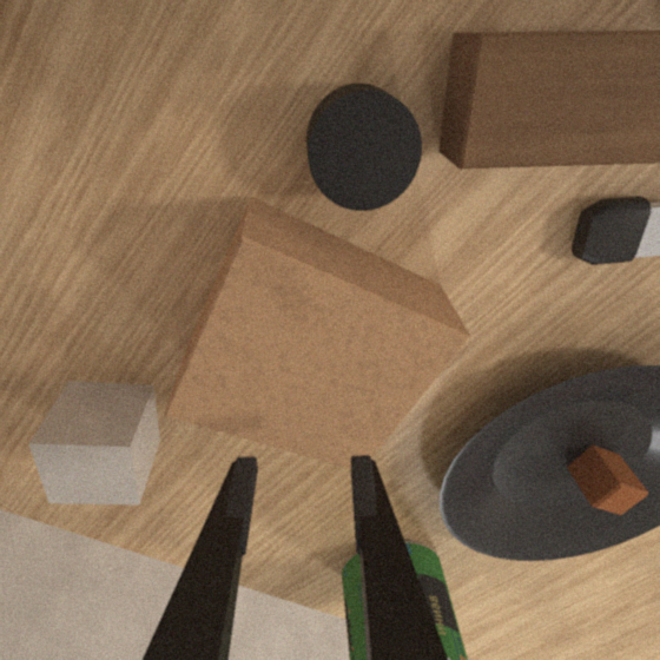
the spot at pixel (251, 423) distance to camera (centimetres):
16.7
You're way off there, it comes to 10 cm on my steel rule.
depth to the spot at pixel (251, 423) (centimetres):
10
